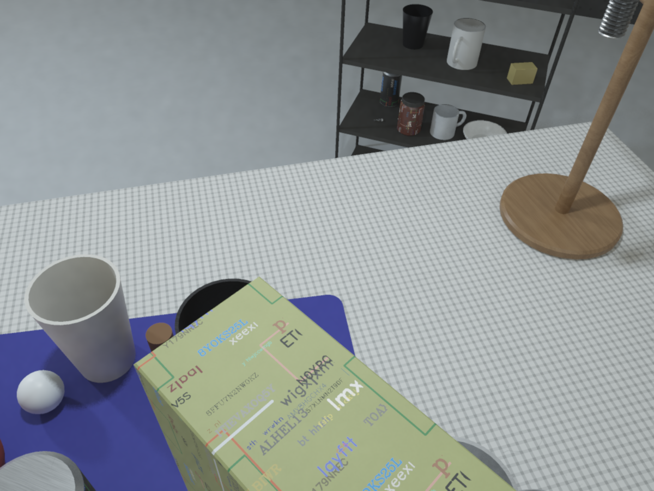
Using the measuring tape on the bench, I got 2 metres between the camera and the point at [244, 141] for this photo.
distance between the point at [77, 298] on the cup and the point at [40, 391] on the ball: 0.078 metres
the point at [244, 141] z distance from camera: 2 metres
